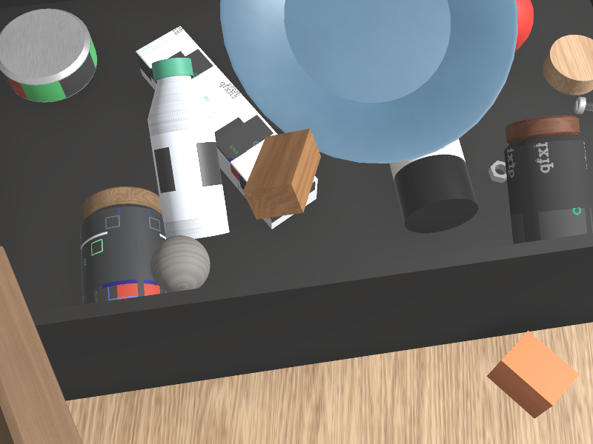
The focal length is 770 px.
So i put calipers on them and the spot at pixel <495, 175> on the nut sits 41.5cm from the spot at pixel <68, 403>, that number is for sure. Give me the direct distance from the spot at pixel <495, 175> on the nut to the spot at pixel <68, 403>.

41.5cm

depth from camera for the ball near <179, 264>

56.4cm

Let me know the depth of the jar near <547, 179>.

61.5cm

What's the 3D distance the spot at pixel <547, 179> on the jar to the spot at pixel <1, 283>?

45.2cm

